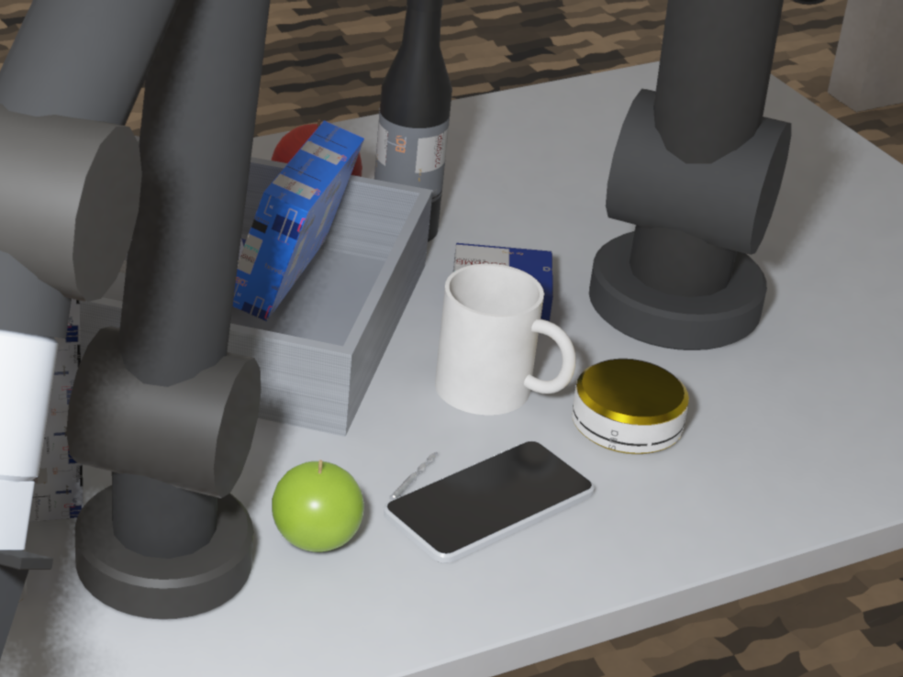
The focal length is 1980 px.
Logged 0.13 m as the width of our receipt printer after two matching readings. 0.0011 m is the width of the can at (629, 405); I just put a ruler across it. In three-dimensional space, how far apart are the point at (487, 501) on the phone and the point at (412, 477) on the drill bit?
0.06 m.

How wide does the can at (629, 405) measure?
It looks closer to 0.08 m, so I'd double-check that 0.0011 m.

